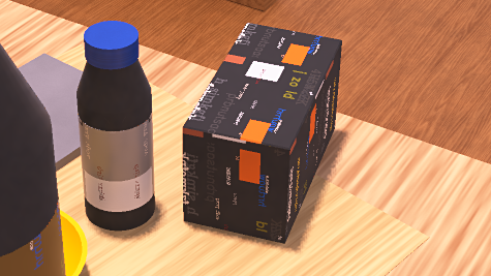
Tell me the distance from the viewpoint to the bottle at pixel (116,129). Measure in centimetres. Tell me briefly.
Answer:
I'd estimate 65.2 cm.
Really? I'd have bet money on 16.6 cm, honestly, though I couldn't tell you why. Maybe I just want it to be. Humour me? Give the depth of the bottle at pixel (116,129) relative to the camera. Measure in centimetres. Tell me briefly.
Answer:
The bottle at pixel (116,129) sits about 65.2 cm away.
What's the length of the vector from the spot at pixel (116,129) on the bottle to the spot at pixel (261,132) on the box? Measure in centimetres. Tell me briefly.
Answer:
8.1 cm
